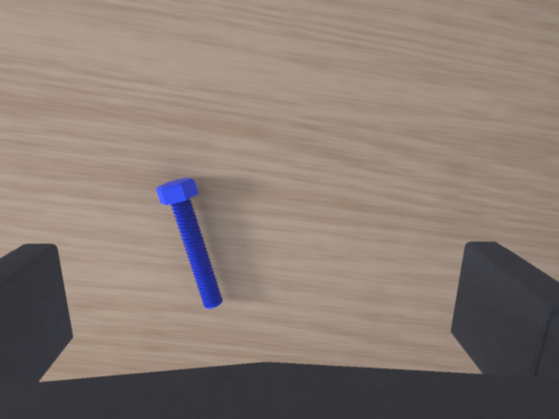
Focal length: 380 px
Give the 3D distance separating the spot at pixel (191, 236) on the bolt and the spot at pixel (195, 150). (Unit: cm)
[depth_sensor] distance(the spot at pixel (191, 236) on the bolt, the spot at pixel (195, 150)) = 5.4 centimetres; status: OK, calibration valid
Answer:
5.4
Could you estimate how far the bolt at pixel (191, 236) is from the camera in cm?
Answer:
23.7
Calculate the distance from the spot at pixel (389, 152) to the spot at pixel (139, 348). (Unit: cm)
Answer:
22.1
